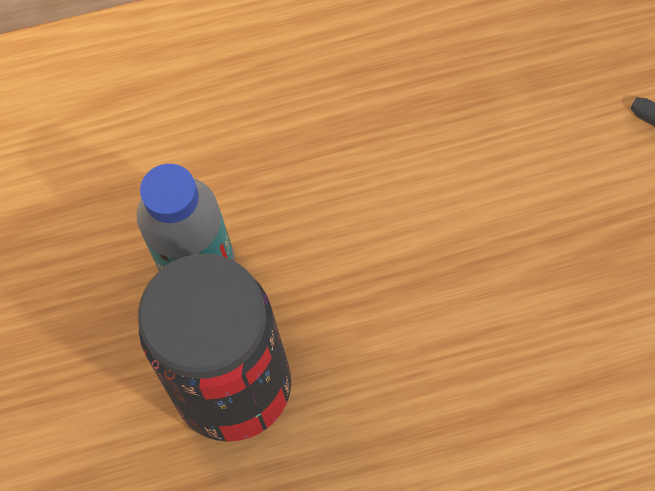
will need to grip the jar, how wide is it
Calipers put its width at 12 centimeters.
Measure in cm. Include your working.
True span ~ 12.0 cm (your figure)
So the width is 12.0 cm.
